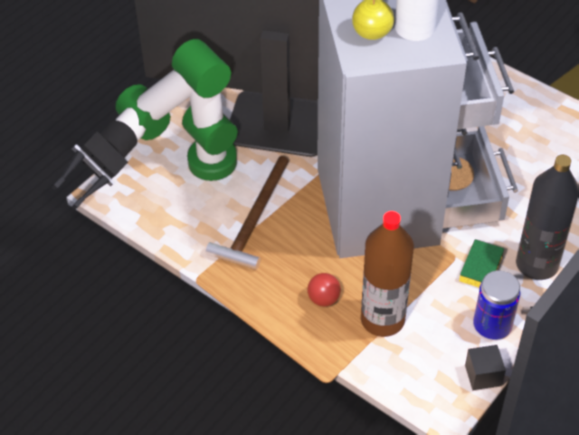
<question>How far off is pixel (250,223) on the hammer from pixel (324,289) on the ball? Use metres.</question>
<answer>0.25 m</answer>
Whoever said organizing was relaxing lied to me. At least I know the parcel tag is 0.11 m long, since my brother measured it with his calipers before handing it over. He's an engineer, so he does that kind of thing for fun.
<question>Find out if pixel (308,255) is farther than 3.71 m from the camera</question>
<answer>no</answer>
